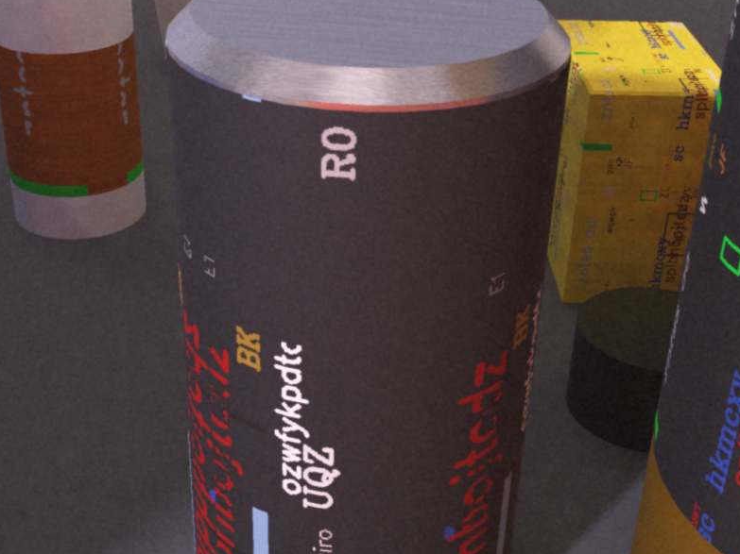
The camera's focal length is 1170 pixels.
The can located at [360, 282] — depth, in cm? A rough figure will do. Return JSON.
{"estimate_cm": 18}
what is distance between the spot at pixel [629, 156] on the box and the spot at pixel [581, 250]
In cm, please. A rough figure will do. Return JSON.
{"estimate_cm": 3}
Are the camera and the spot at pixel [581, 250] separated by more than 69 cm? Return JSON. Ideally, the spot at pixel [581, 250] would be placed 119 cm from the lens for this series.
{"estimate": false}
